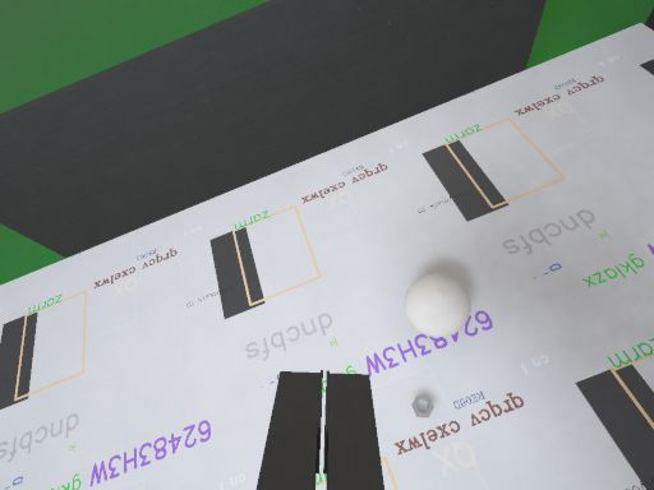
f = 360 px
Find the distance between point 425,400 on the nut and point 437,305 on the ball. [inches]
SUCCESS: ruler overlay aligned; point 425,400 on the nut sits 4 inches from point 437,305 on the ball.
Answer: 4
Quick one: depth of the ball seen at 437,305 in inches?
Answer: 14.2
